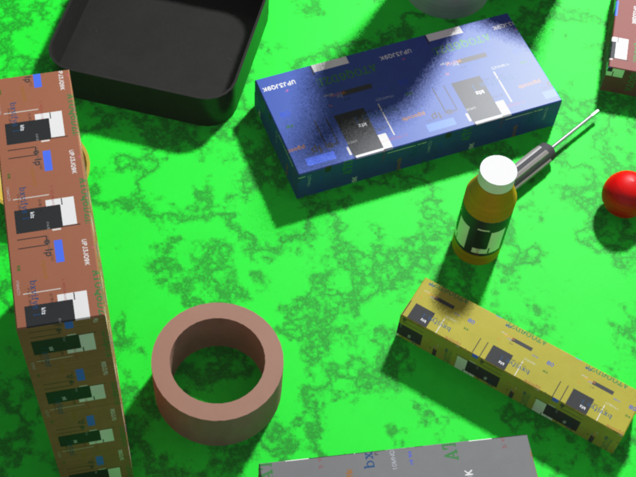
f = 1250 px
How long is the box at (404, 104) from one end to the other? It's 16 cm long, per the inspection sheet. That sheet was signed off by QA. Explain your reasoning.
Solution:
Real span ≈ 16.0 cm, as given
So the length is 16.0 cm.
